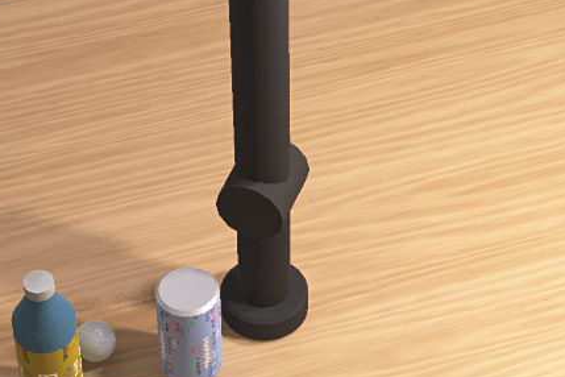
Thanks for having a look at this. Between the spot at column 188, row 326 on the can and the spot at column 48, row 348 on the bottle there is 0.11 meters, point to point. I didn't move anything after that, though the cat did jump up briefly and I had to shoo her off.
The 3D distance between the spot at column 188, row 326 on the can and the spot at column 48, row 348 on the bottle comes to 0.11 meters.
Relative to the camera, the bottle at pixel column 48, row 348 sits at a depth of 1.49 meters.
